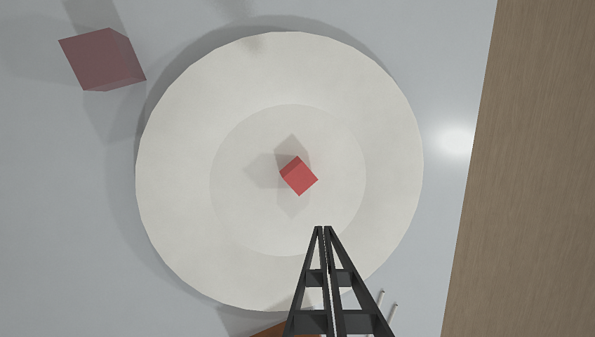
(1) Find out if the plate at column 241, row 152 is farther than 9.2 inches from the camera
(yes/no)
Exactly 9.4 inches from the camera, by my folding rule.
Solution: yes
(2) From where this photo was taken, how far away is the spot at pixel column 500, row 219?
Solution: 49.8 inches
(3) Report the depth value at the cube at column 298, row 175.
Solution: 9.1 inches
